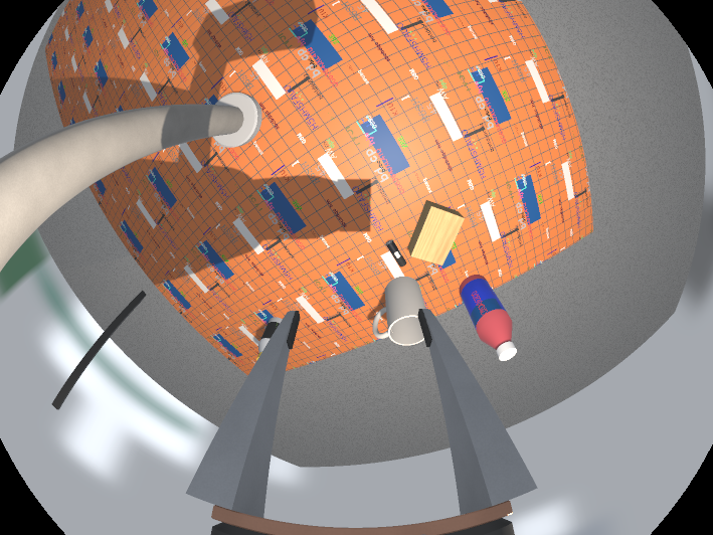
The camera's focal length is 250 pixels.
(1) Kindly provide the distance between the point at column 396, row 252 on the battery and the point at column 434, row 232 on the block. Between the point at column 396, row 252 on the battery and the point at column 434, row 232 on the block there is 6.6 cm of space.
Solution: 6.6 cm.
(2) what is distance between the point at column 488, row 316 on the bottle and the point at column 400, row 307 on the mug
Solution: 12.5 cm.
